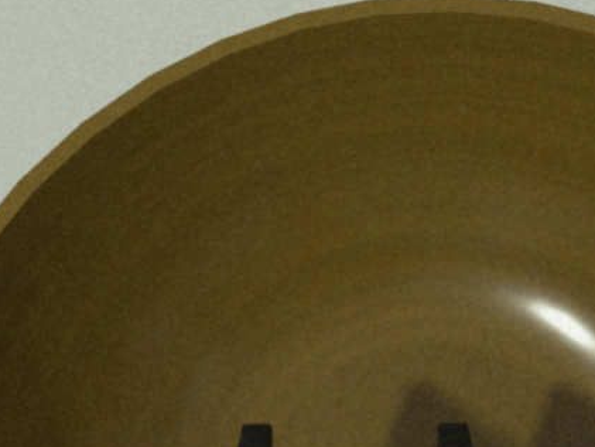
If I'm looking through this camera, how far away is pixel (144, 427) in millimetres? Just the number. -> 147
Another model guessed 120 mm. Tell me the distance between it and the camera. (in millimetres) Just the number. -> 147
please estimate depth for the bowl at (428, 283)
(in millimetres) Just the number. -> 155
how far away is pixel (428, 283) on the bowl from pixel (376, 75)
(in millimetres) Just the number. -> 37
